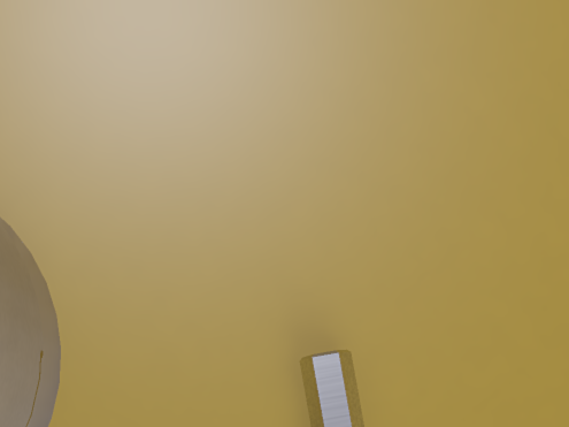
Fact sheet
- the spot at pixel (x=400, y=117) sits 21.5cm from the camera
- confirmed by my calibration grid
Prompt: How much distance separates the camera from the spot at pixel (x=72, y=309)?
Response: About 21.2cm

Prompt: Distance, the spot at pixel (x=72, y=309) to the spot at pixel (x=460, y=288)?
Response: About 4.8cm

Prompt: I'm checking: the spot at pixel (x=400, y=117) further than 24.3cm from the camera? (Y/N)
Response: N

